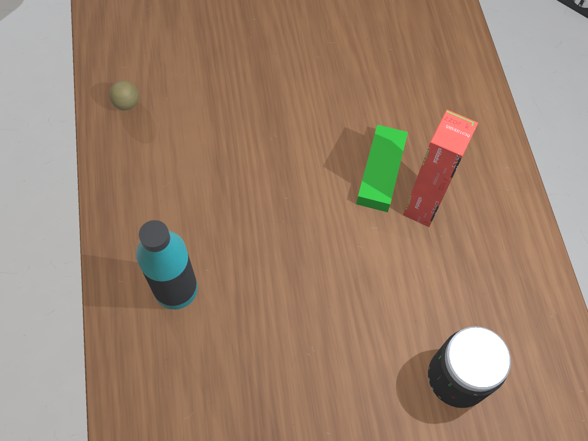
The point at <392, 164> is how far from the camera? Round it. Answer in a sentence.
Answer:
It's 36 inches away.
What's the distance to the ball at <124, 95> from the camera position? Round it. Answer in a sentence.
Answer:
That's 37 inches.
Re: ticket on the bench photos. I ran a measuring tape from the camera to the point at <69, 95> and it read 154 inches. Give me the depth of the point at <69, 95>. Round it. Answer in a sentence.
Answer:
That's 154 inches.
